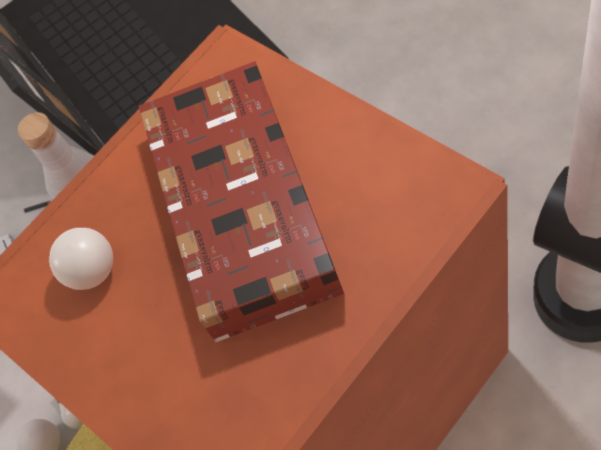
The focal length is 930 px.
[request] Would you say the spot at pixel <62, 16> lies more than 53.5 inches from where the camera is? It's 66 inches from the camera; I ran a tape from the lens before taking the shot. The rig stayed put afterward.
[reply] Yes
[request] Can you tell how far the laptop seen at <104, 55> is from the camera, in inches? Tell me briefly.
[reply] In camera coordinates, the laptop seen at <104, 55> has a depth of 63.4 inches.
